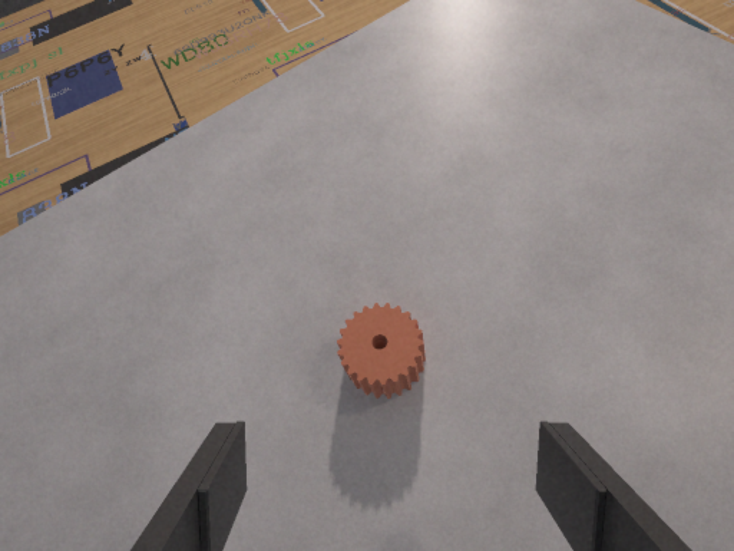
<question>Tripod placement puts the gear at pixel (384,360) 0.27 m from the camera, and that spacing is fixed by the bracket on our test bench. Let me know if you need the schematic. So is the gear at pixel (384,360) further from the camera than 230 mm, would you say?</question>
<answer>Yes</answer>
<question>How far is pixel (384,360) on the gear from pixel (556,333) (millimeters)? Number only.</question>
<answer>112</answer>
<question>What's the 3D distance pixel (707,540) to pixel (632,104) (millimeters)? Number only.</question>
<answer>311</answer>
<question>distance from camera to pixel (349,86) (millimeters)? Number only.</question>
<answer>440</answer>
